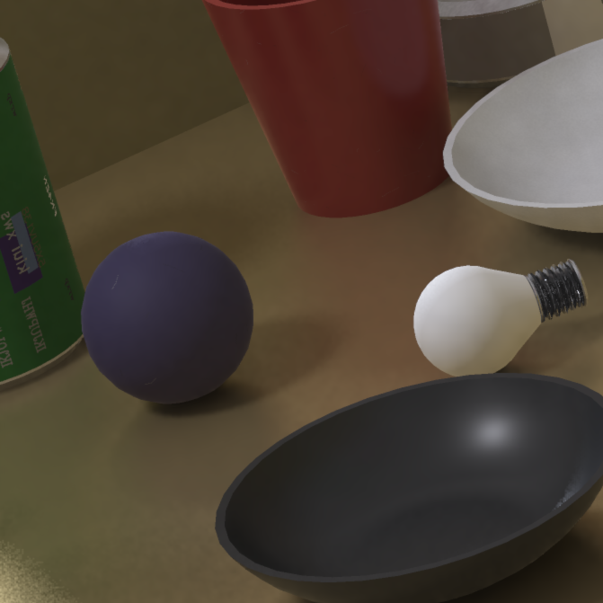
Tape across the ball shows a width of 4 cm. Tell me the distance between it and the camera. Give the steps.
Physical span = 4.0 cm (from the question)
Edges: (106, 257), (227, 377)
Apparent span = √((227 − 106)² + (377 − 257)²) = 170 px
Focal length ≈ 5150 px
Depth = focal length × physical span / apparent span = 5150 × 4.0 / 170 = 121.2 cm
